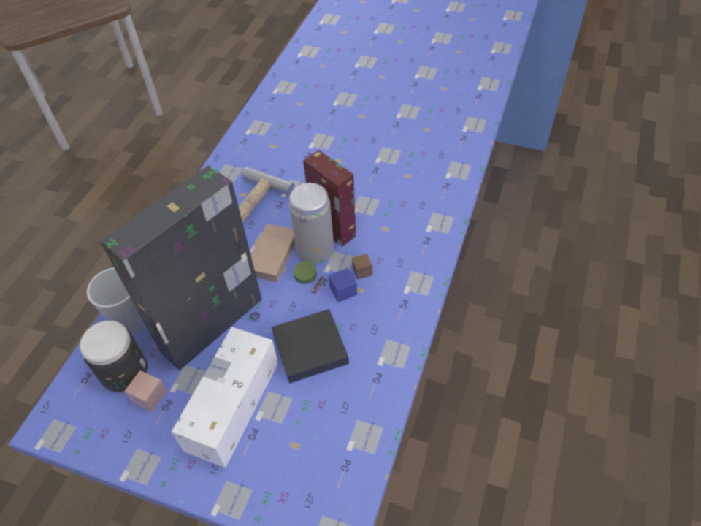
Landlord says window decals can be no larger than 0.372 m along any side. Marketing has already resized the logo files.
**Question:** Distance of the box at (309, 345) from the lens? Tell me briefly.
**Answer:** Maybe 1.028 m.

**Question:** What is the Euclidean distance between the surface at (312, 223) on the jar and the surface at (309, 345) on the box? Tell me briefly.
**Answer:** Approximately 0.206 m.

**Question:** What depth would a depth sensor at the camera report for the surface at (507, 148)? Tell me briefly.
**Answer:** The surface at (507, 148) sits about 2.347 m away.

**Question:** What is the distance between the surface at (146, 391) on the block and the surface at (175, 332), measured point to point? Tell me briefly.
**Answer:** My estimate is 0.102 m.

